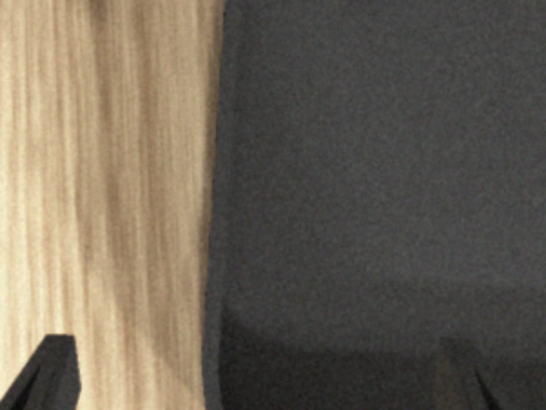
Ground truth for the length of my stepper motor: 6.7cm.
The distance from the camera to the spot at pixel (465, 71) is 22.6cm.
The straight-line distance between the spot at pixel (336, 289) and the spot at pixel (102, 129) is 7.8cm.
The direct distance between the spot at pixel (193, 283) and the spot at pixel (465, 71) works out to 9.8cm.
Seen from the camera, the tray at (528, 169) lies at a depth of 22.4cm.
